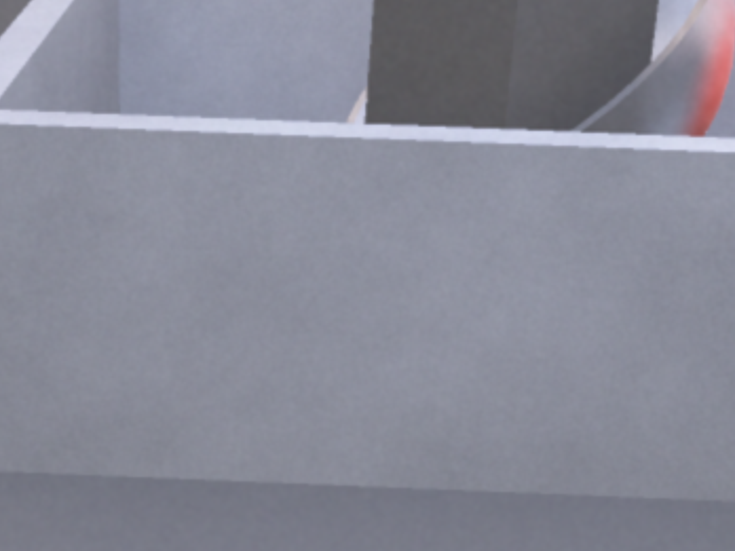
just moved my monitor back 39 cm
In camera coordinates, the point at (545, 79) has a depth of 44.5 cm.
